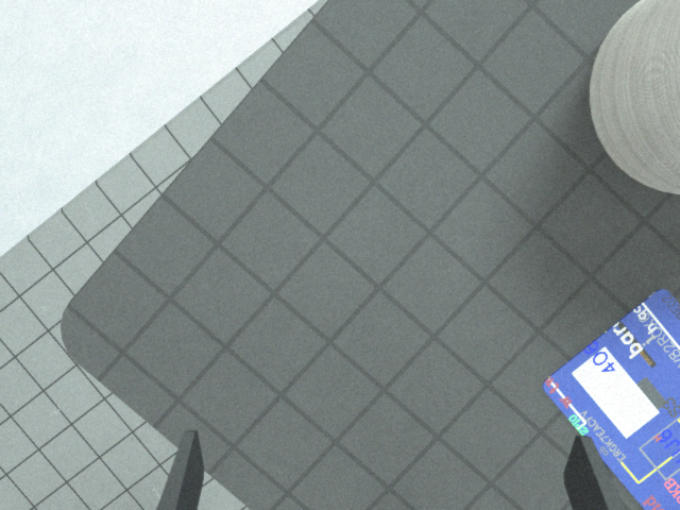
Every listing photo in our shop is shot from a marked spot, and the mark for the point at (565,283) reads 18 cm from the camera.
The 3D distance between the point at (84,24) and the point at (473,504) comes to 95 cm.
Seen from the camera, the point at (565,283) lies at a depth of 18 cm.
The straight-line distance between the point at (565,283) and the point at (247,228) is 9 cm.
